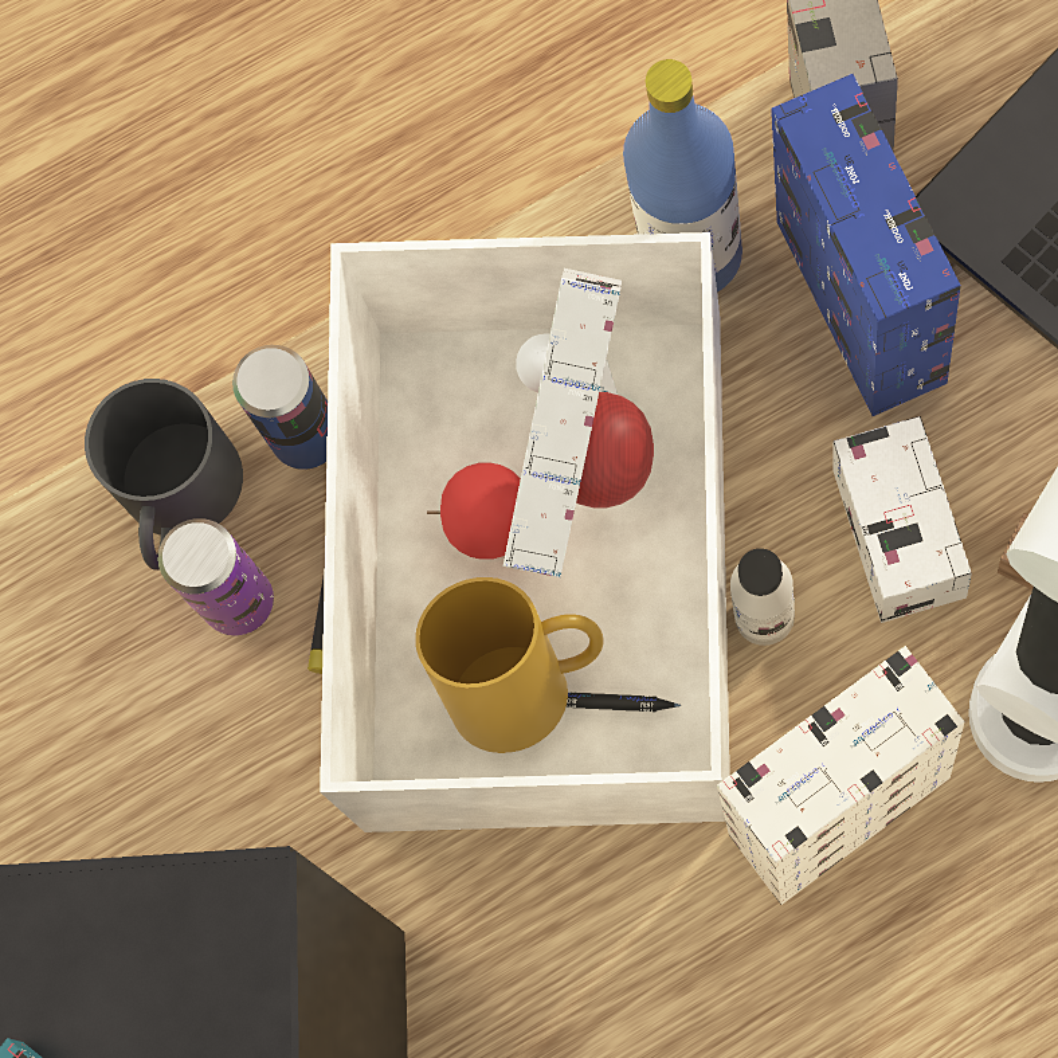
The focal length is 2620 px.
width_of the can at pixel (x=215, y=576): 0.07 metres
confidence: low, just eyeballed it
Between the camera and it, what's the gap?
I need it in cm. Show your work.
Real size ≈ 5.1 cm
Edges: (189, 604), (242, 551)
Size in pixels = √((242 - 189)² + (604 - 551)²) = 75 px
Distance = focal length · real size / size in pixels = 2620 · 5.1 / 75 = 178.2 cm
